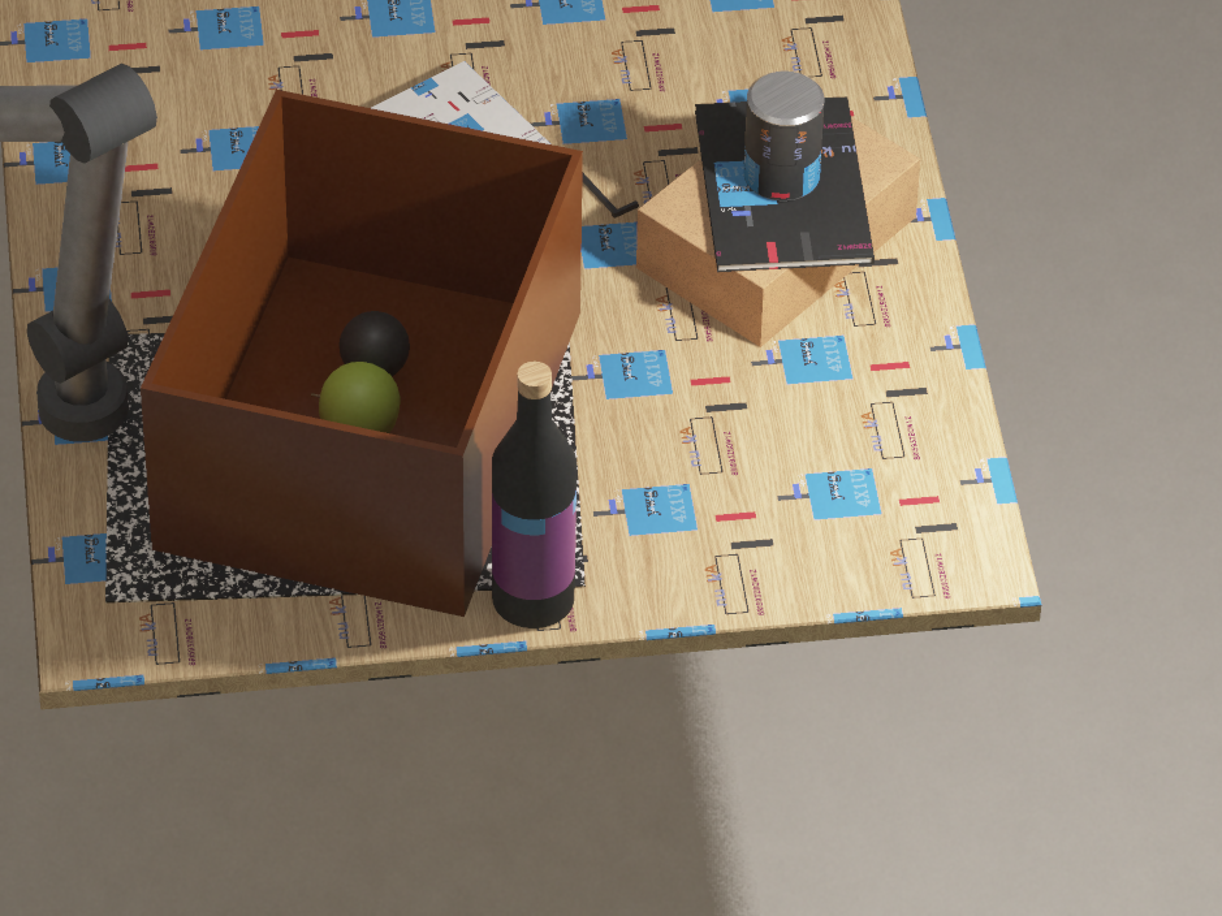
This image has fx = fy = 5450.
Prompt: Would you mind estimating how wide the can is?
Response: 0.07 m

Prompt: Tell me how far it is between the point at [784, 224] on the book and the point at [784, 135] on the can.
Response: 0.1 m

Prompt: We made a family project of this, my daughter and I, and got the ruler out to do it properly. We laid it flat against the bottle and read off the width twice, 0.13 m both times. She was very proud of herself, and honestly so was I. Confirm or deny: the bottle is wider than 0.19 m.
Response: no

